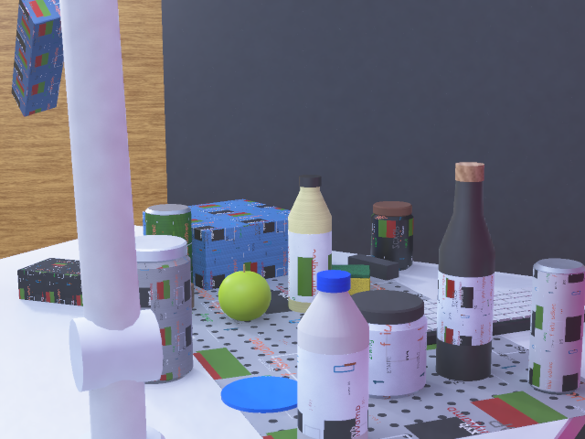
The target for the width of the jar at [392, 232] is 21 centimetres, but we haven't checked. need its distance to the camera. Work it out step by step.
True span: about 6.5 cm
Opposite edges: (371, 235), (413, 236)
Span in pixels = sqrt((413 - 371)^2 + (236 - 235)^2) = 42 px
Focal length: about 920 px
Depth = focal length * true span / span in pixels = 920 * 6.5 / 42 = 142.4 cm
